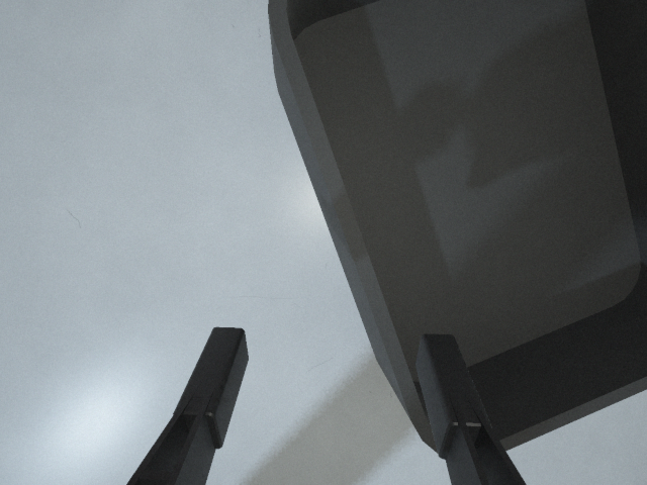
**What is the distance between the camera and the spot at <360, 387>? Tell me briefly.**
8.5 in from the camera.

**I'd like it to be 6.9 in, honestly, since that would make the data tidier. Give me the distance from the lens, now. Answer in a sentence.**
It's about 8.5 in away.

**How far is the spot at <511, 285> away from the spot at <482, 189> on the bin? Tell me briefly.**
Roughly 2.6 in.

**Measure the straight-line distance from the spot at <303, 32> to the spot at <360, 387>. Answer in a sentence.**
It's about 8.6 in.

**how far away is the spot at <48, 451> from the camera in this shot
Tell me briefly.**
Maybe 7.9 in.

